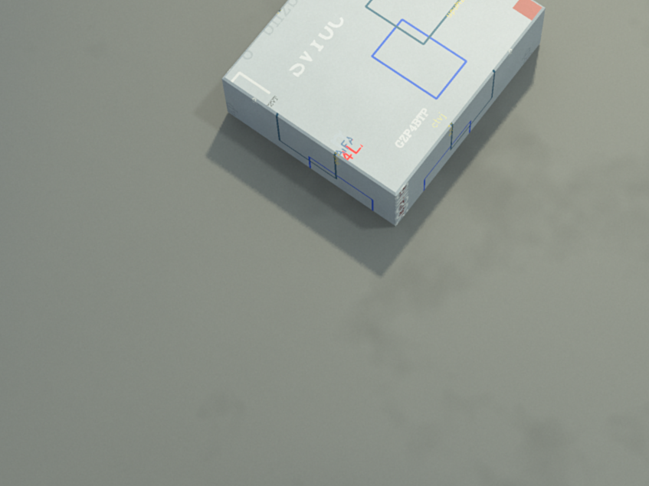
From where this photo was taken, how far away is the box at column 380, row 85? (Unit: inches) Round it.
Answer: 27
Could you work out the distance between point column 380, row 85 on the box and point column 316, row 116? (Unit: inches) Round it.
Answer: 1
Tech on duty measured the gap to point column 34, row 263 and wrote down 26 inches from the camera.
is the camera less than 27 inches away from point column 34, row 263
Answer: Yep.
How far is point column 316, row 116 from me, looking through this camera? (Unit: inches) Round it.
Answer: 25
